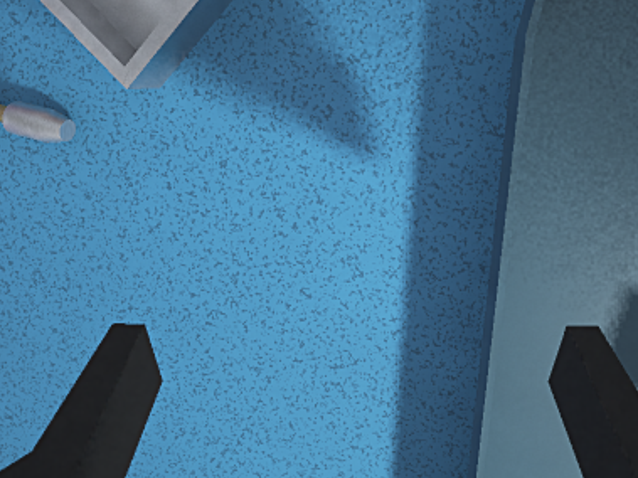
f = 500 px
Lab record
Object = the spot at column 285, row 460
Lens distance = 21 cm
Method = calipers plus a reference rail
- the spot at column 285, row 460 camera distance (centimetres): 21
